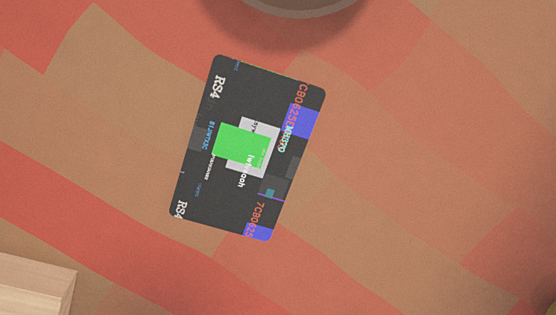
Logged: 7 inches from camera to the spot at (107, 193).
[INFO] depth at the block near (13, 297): 7 inches
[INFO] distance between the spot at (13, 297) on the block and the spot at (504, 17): 8 inches
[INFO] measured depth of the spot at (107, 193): 7 inches
